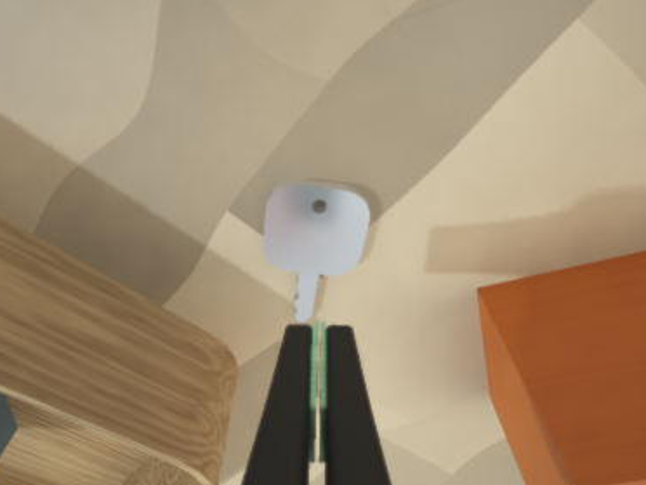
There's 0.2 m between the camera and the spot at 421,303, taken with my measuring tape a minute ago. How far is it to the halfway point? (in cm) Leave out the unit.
10
